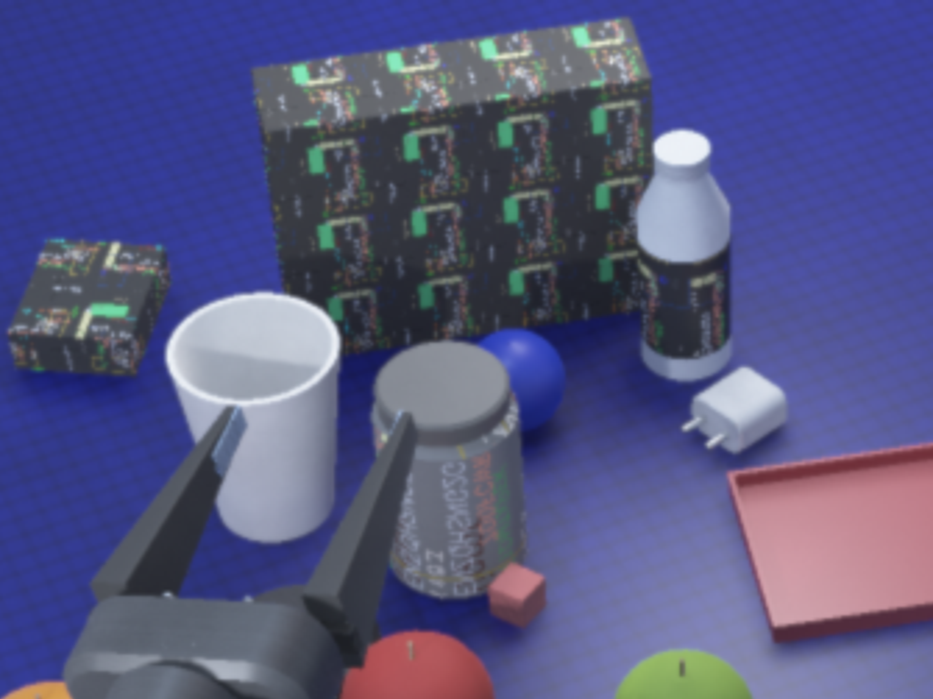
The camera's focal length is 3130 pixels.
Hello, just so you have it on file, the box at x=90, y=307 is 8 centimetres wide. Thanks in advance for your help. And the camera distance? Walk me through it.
Real size = 8.0 cm (from the question)
Opposite edges: (20, 302), (156, 312)
Size in pixels = sqrt((156 - 20)^2 + (312 - 302)^2) = 136 px
Depth = focal length * real size / size in pixels = 3130 * 8.0 / 136 = 184.1 cm
